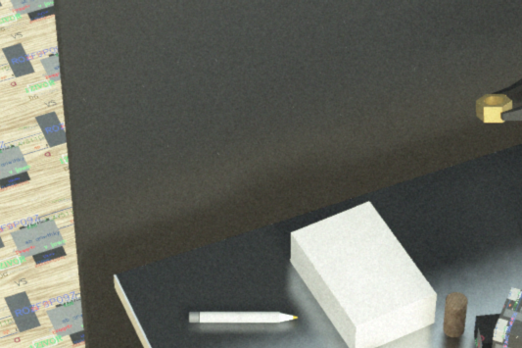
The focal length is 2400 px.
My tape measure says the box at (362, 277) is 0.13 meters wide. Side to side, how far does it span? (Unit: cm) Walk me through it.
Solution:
Physical span = 13.0 cm, as given
So the width is 13.0 cm.
